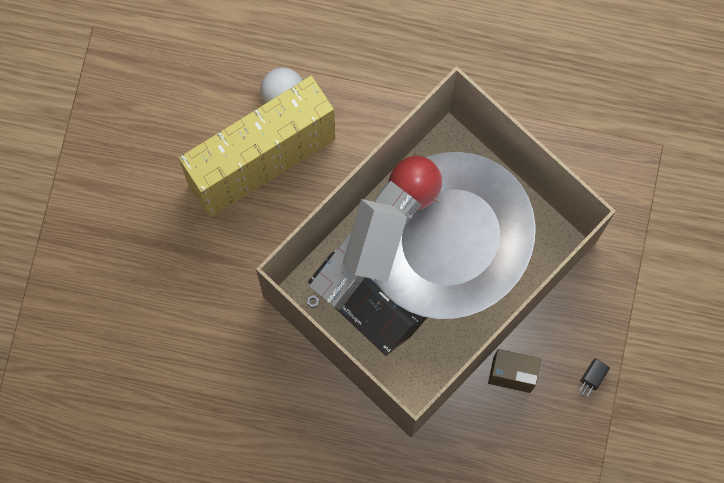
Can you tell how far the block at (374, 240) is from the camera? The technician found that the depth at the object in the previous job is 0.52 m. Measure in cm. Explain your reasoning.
Physical span: about 7.0 cm
Endpoints: (350, 233), (398, 247)
Span in the image = sqrt((398 - 350)^2 + (247 - 233)^2) = 50 px
Focal length: about 1900 px
Depth = focal length * physical span / span in the image = 1900 * 7.0 / 50 = 266.0 cm
